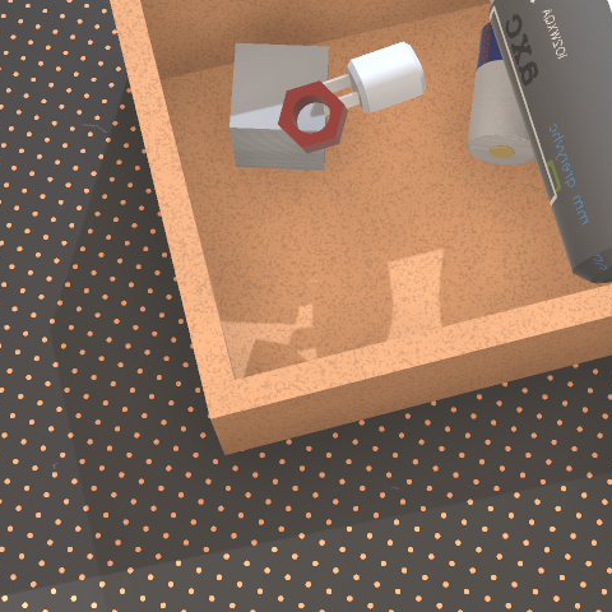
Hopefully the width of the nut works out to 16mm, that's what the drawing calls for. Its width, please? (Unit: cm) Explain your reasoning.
Depth ≈ 50.9 cm
Endpoints: (287, 91), (338, 142)
Size in the image = √((338 − 287)² + (142 − 91)²) = 72 px
Focal length ≈ 1200 px
True size = depth × size in the image ÷ focal length = 50.9 × 72 ÷ 1200 = 3.1 cm
